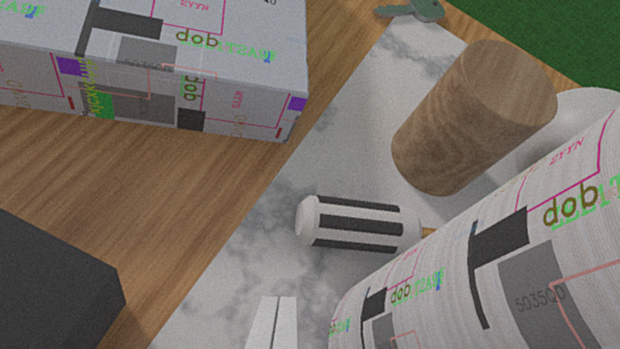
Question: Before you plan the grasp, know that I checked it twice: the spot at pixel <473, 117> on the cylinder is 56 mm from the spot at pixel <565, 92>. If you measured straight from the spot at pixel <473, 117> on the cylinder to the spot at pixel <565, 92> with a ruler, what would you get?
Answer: 56 mm

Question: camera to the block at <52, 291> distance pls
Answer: 81 mm

